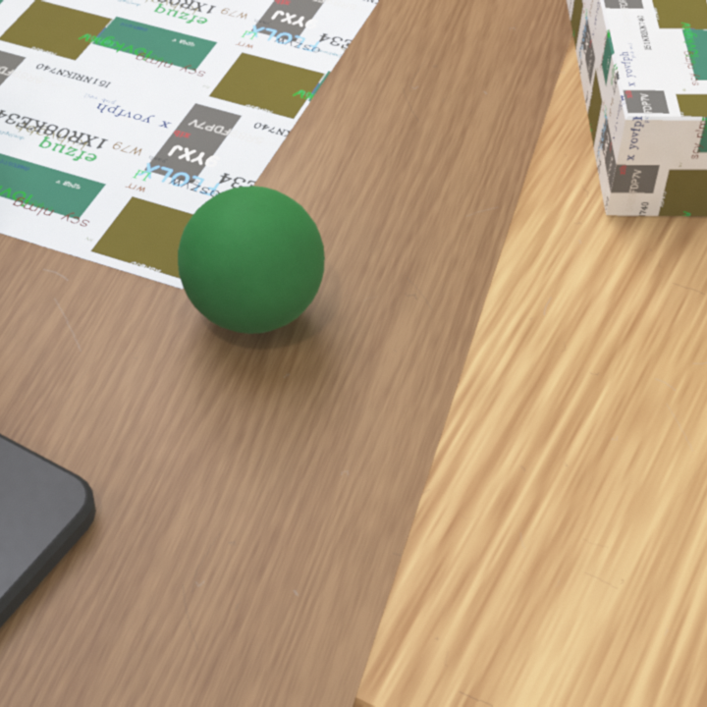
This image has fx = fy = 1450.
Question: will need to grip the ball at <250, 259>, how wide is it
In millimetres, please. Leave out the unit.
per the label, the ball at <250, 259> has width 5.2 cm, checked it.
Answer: 52

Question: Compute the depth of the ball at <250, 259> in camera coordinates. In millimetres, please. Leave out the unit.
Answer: 502

